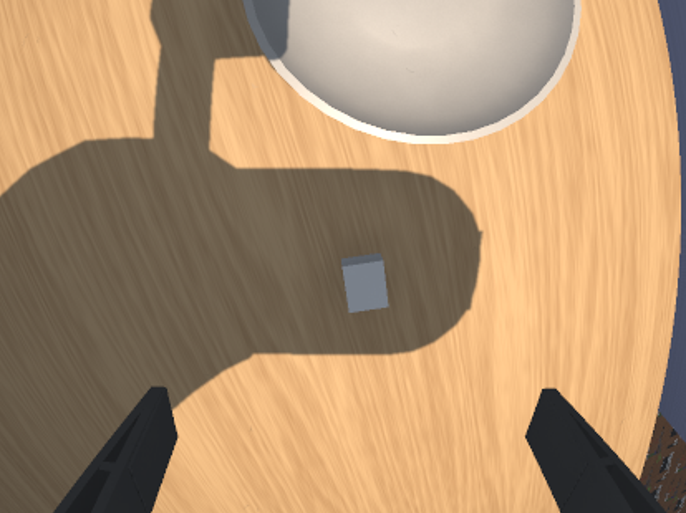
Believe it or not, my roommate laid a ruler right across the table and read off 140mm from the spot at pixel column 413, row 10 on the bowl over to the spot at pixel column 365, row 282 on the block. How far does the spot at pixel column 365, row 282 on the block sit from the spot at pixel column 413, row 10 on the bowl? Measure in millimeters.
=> 140mm
